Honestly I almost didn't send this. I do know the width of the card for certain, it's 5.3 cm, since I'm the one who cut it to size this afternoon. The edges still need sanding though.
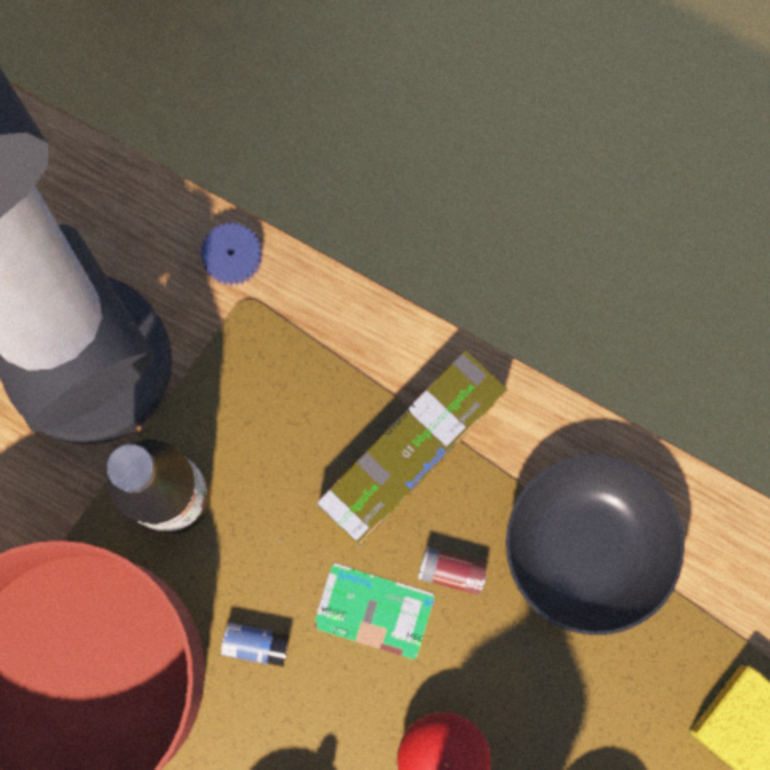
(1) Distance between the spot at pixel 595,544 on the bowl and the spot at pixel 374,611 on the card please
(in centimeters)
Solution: 18.5
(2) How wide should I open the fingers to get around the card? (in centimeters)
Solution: 5.3
